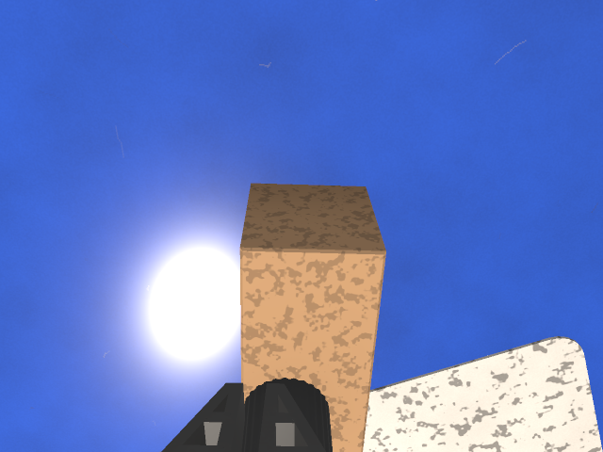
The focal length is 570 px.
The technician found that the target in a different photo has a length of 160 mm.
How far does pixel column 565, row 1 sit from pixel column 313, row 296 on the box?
128 mm
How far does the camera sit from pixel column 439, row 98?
202 mm
